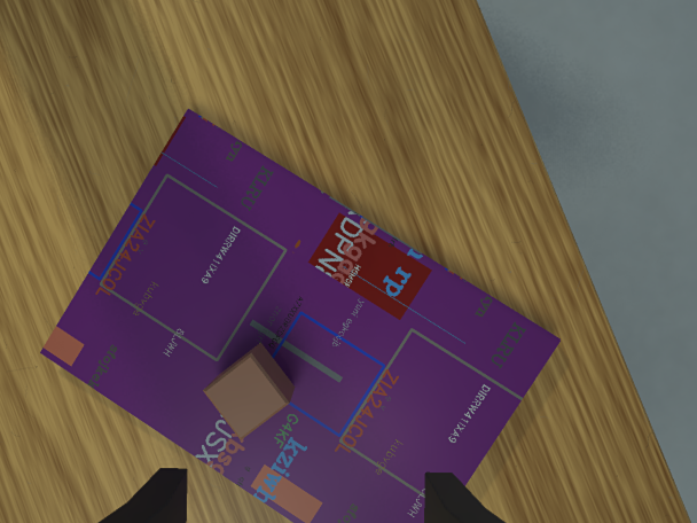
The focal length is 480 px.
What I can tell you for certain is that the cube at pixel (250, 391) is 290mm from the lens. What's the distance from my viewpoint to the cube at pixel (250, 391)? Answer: 290mm
